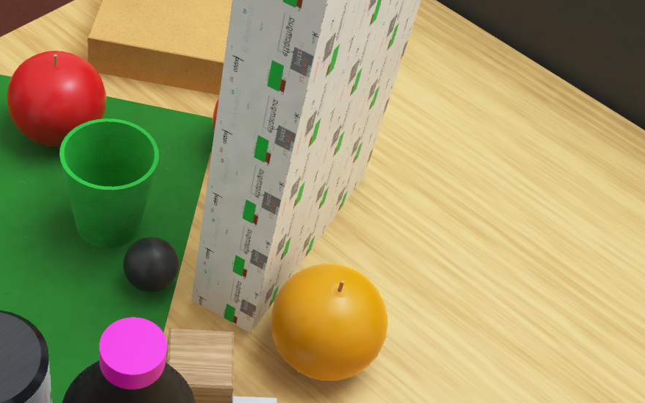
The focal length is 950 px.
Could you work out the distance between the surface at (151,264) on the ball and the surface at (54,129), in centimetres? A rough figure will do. ~14 cm
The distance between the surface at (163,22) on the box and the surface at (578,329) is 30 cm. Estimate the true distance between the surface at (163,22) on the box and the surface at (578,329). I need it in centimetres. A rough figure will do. 30 cm
